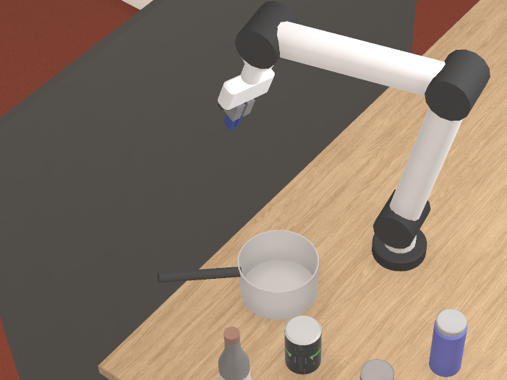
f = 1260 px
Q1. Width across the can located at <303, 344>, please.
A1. about 0.2 feet

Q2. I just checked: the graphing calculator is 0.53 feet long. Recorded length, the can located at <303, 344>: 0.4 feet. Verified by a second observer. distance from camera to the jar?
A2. about 7.9 feet

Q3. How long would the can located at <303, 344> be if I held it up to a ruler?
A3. 0.4 feet

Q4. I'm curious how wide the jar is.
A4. about 0.2 feet

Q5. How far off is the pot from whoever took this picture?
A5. about 8.7 feet

